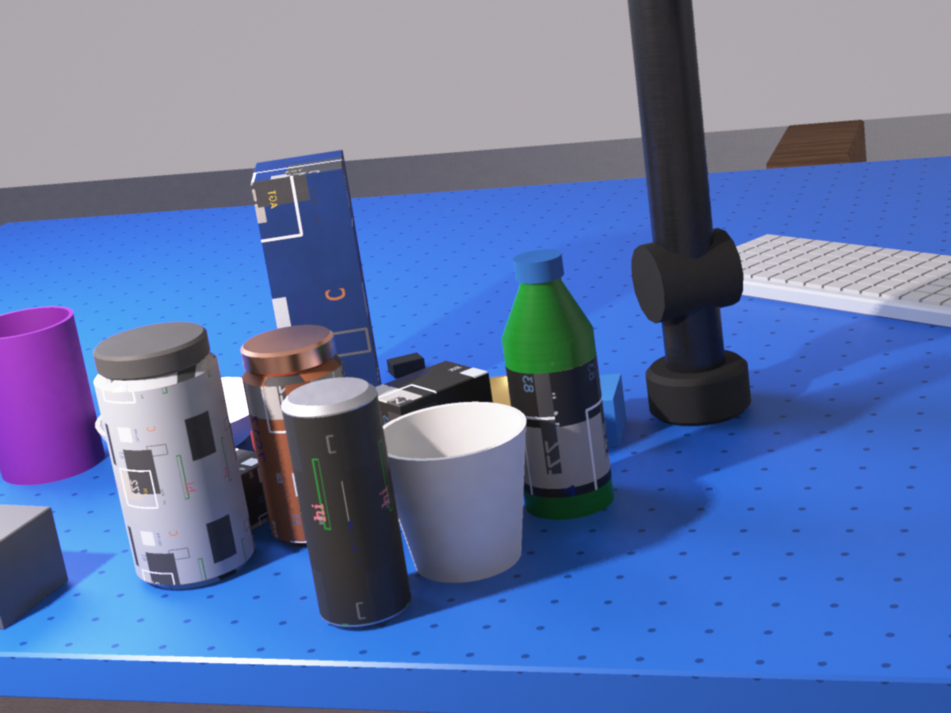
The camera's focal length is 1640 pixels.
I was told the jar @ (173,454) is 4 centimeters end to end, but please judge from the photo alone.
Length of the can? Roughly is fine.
14 centimeters

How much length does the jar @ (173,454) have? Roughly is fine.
16 centimeters

